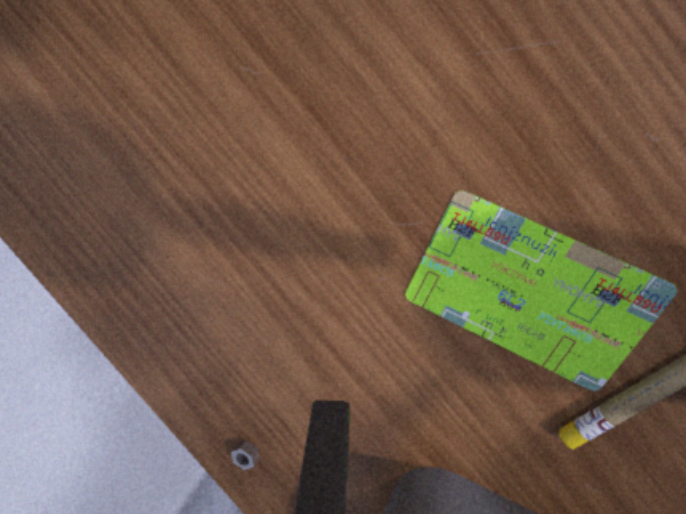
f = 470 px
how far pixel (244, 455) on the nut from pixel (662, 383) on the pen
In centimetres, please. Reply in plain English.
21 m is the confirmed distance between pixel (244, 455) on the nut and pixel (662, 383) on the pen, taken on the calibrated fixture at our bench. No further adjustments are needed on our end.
About 21 centimeters, going by the photo. Is 21 m a typo?

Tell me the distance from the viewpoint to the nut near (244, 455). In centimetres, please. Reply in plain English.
Around 28 centimeters.

